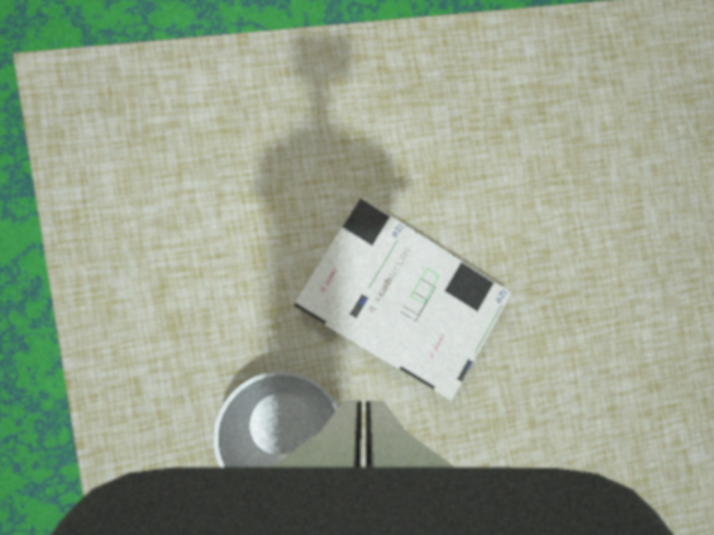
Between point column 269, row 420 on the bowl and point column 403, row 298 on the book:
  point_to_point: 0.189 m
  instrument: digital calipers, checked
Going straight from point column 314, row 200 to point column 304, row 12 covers 1.186 m.
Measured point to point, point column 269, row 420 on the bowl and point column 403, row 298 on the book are 0.189 m apart.
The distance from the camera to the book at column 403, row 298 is 0.451 m.
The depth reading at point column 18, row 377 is 1.248 m.
